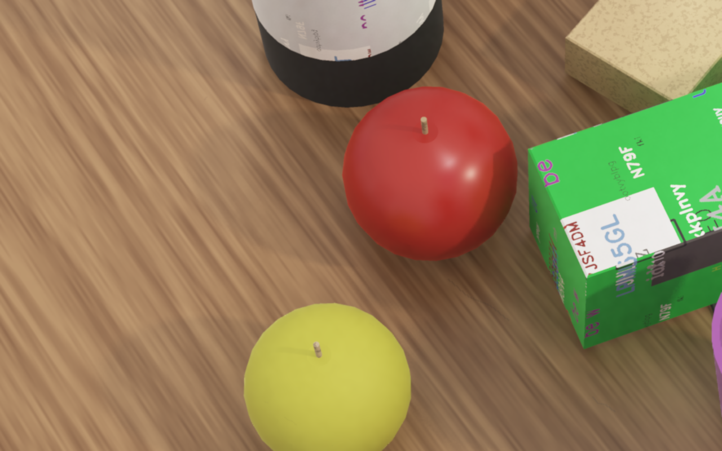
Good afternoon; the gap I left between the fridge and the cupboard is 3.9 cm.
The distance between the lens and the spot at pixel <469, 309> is 80 cm.
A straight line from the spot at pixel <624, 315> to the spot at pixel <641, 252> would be 5 cm long.
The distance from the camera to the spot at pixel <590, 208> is 74 cm.
